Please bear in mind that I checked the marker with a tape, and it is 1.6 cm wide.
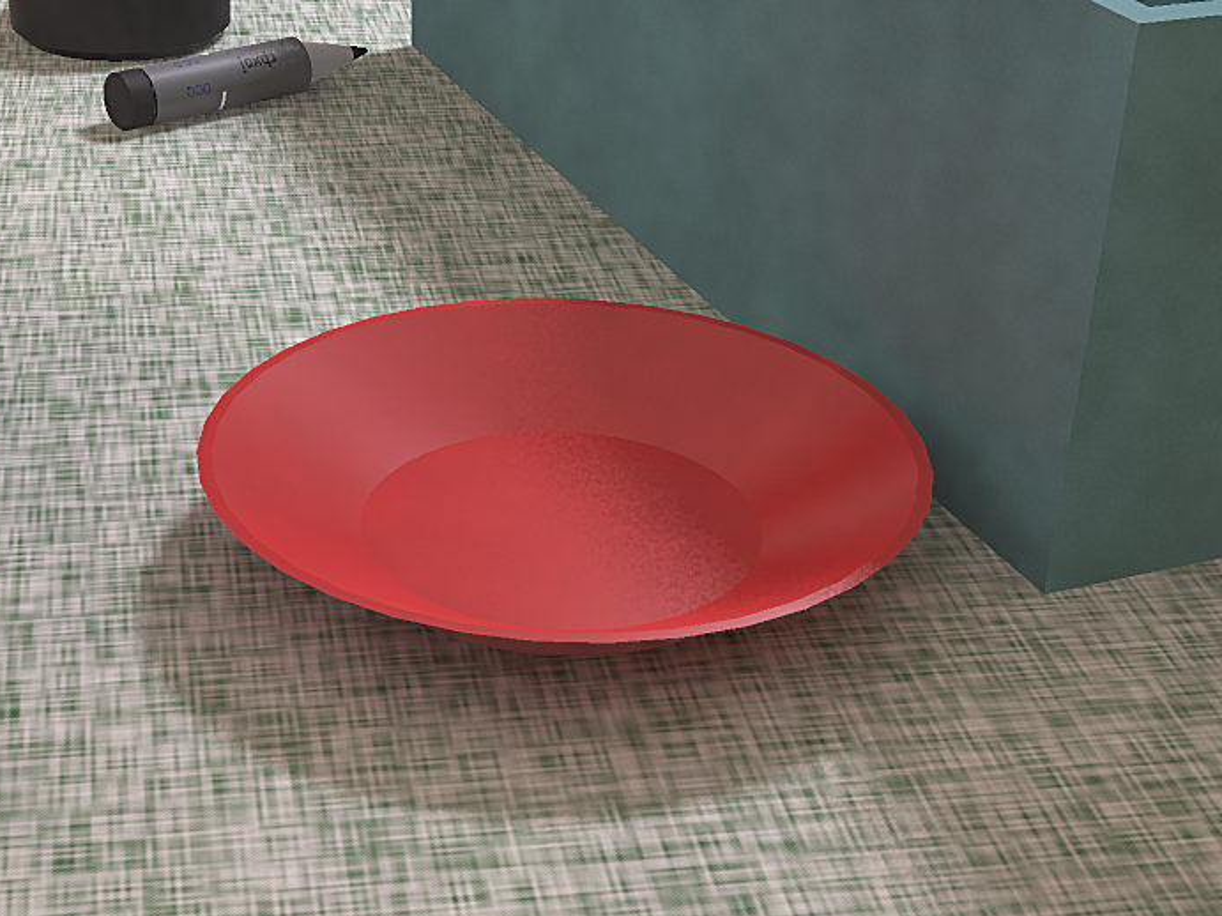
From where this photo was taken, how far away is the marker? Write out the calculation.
Actual size = 1.6 cm (as stated)
Edges: (230, 50), (241, 106)
Size in pixels = √((241 - 230)² + (106 - 50)²) = 57 px
Focal length ≈ 2290 px
Depth = focal length × actual size / size in pixels = 2290 × 1.6 / 57 = 64.3 cm
